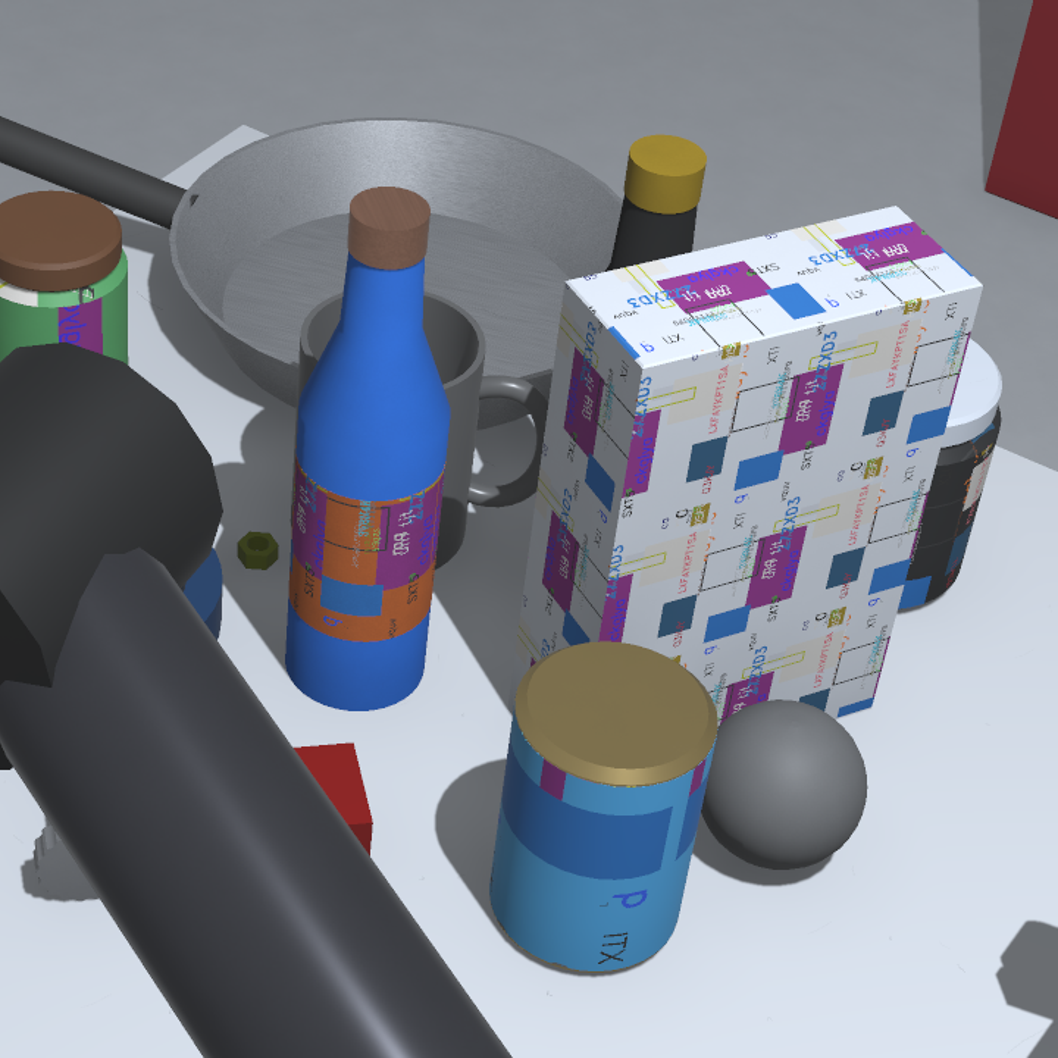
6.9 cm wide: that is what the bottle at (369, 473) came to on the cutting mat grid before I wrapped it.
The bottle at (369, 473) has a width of 6.9 cm.
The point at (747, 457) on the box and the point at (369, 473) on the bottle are 17.2 cm apart.
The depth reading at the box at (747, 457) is 111.2 cm.
